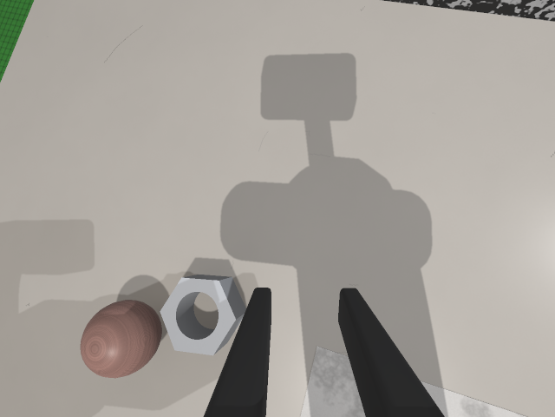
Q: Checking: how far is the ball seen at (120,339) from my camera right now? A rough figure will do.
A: 14cm or so.
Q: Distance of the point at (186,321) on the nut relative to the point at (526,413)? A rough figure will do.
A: I'd say 18cm.
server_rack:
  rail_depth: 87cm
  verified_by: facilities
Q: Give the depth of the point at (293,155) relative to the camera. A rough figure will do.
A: Depth: 18cm.
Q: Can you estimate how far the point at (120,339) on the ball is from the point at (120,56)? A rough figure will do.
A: Roughly 20cm in a straight line.
